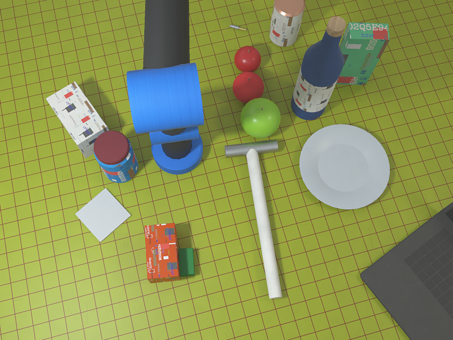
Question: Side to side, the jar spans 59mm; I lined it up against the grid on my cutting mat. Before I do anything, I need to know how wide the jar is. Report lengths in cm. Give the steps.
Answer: Actual size ≈ 5.9 cm (from the question)
There's nothing to calculate: the width is 5.9 cm.
